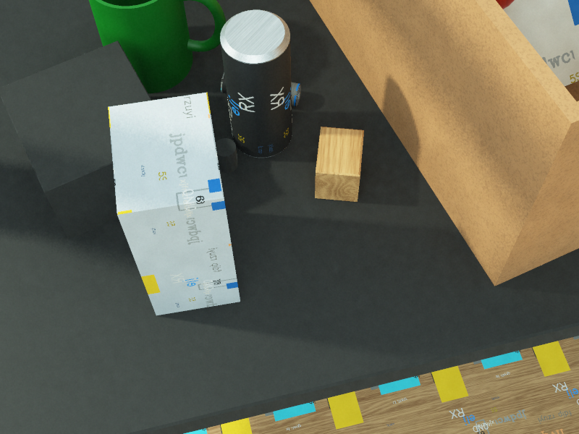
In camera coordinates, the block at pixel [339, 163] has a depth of 679 mm.
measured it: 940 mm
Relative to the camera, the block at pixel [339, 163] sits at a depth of 940 mm.
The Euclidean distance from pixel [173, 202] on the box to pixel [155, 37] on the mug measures 330 mm.
